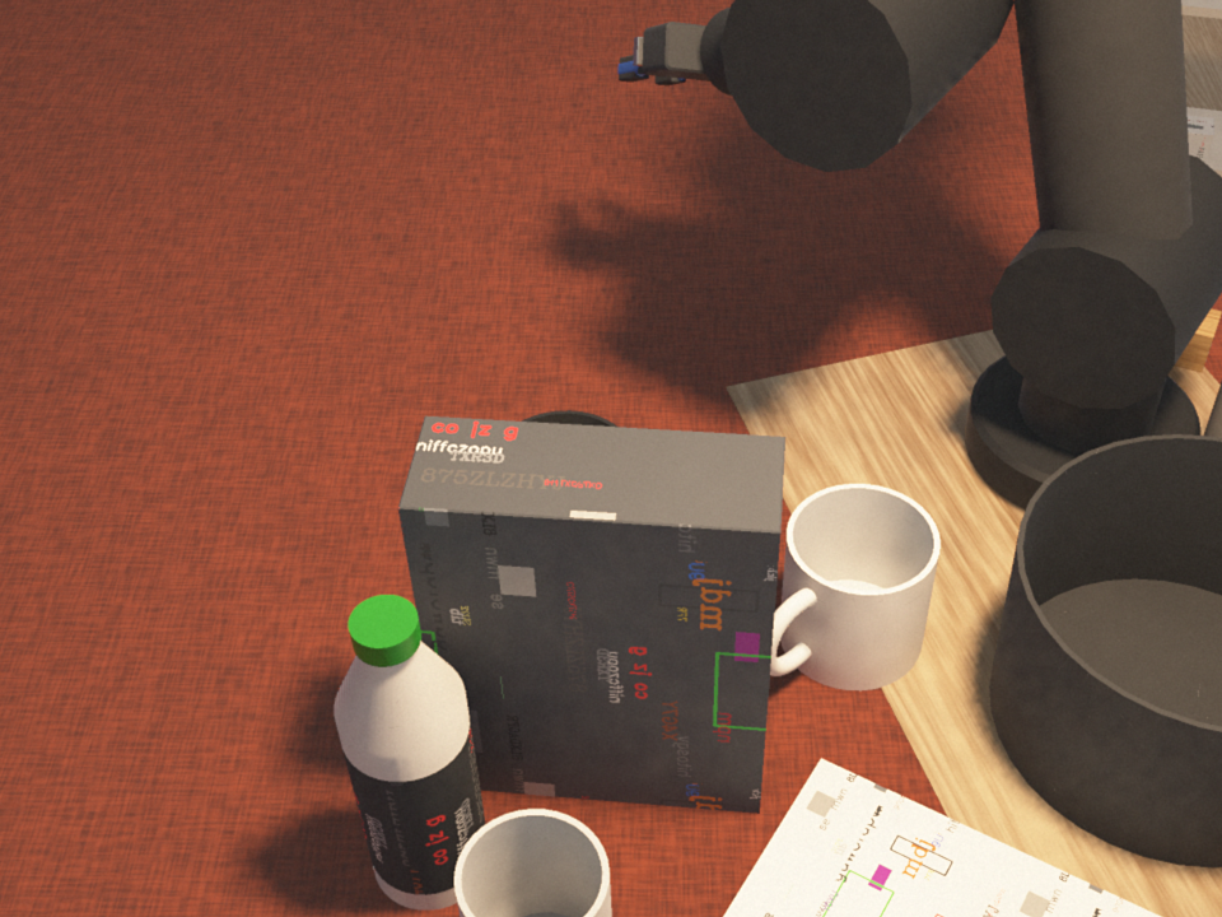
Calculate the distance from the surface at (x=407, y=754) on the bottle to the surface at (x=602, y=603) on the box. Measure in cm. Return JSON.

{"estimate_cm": 11}

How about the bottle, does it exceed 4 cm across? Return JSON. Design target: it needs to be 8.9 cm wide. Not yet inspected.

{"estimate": true}

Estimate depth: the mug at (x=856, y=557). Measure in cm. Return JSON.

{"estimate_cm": 90.1}

